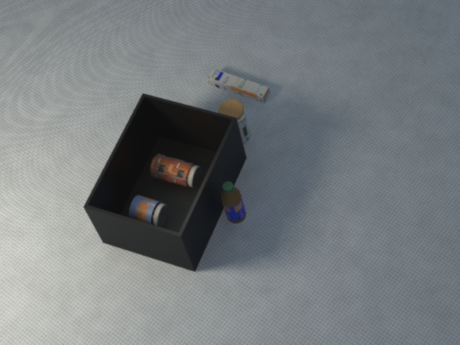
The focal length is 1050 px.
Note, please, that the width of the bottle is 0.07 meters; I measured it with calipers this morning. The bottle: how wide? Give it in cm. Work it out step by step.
Actual size = 7.0 cm (as stated)
So the width is 7.0 cm.
